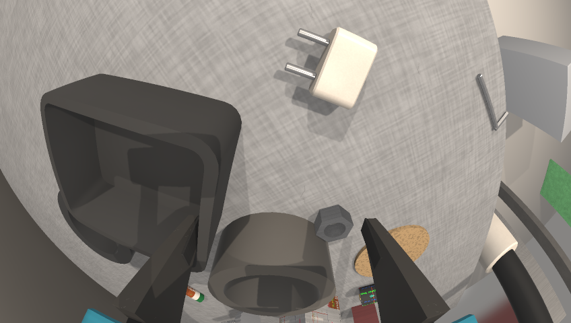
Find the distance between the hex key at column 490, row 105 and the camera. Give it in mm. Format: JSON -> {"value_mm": 107}
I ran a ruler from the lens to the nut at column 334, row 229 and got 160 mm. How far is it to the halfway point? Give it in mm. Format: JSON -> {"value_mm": 80}
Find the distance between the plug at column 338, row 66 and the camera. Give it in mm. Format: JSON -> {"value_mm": 90}
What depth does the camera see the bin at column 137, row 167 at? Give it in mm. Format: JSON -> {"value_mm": 135}
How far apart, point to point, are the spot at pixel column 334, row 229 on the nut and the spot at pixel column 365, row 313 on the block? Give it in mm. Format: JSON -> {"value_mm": 212}
